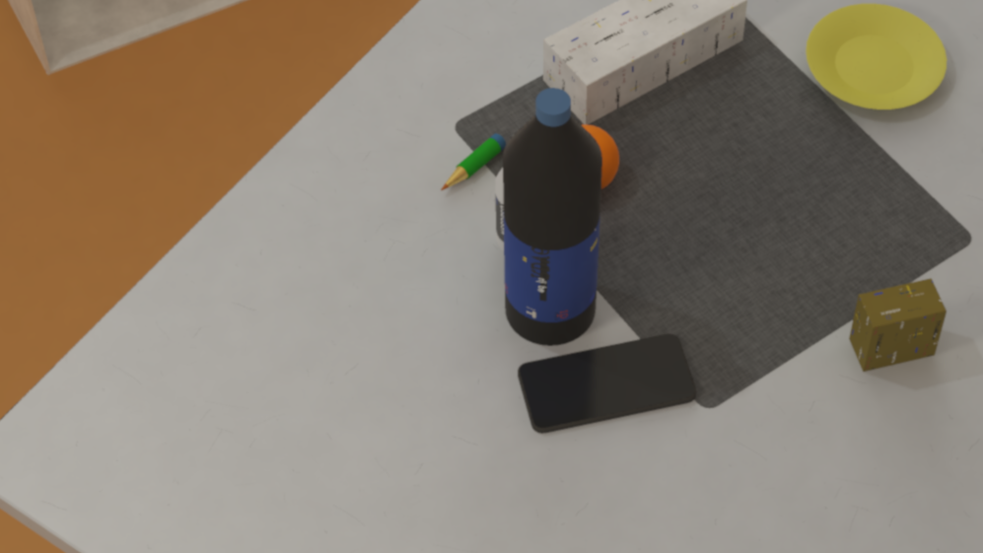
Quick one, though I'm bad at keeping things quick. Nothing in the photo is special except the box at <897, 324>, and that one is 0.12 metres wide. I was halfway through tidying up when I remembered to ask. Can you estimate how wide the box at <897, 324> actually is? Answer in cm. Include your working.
Actual size = 12.0 cm, as given
No estimate is needed, so the answer is 12.0 cm.
